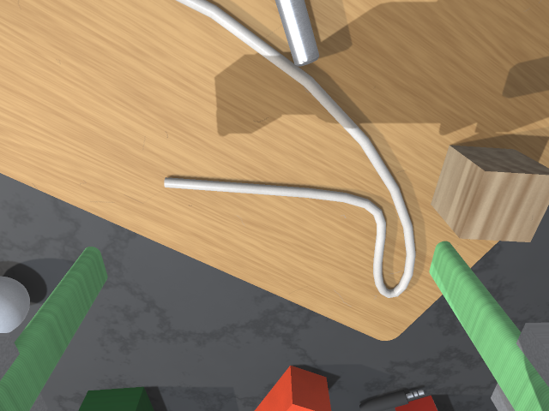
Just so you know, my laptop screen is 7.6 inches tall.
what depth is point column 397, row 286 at 8.9 inches.
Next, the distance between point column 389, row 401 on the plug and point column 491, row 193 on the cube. 7.7 inches.
